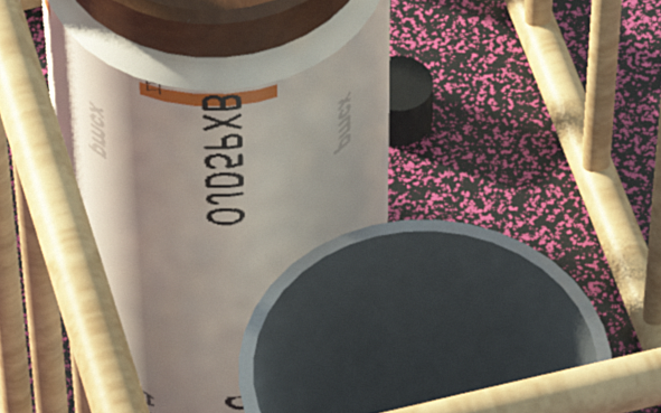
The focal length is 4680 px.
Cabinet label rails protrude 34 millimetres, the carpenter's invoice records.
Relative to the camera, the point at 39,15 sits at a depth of 1157 millimetres.
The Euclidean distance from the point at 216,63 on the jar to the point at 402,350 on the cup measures 81 millimetres.
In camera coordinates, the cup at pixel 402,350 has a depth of 1007 millimetres.
